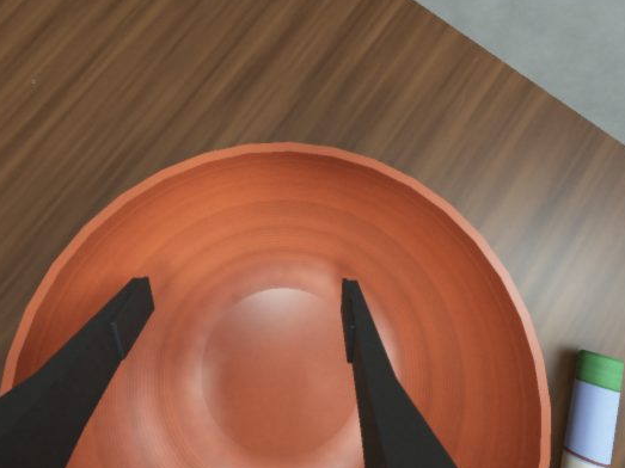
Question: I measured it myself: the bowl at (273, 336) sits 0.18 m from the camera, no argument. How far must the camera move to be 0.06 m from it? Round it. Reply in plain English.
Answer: That would be 0.12 m.

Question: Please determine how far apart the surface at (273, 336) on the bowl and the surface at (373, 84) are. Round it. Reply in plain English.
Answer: I get 0.14 m.

